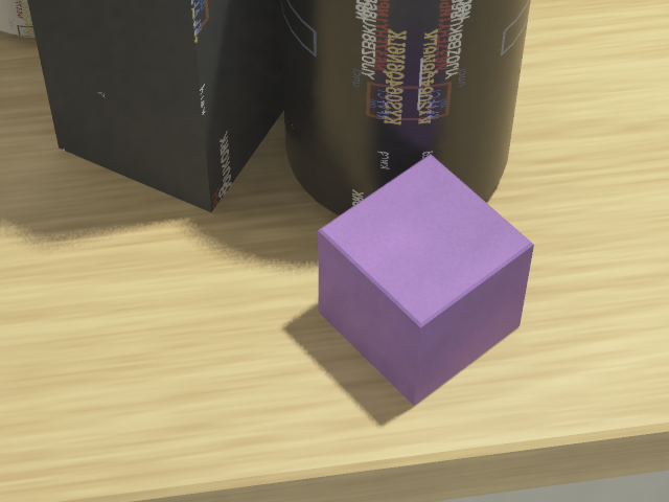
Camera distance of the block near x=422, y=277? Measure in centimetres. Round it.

~47 centimetres

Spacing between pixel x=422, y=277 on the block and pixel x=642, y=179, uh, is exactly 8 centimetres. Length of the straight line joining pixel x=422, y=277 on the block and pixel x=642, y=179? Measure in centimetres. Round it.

8 centimetres

